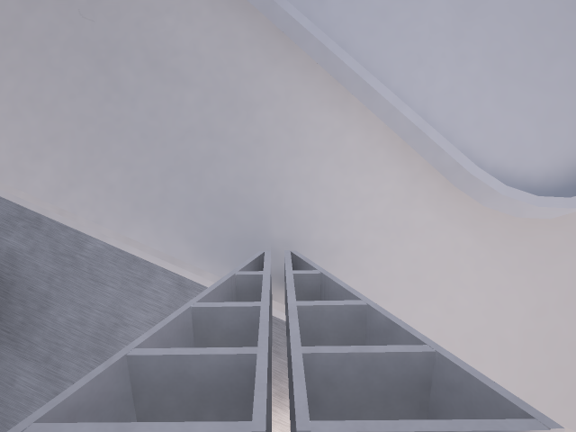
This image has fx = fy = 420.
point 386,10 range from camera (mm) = 158
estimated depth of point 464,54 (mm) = 154
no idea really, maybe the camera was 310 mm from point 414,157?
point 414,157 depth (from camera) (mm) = 144
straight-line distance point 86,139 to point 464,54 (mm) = 137
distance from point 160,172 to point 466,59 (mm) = 116
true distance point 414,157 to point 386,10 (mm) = 59
